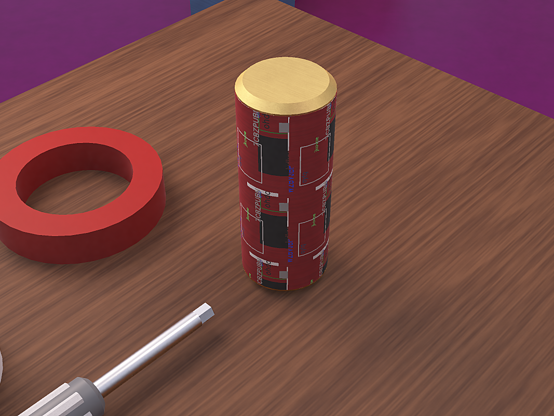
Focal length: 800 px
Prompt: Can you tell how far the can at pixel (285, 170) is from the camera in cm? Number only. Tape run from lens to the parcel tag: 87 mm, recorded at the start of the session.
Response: 41.6

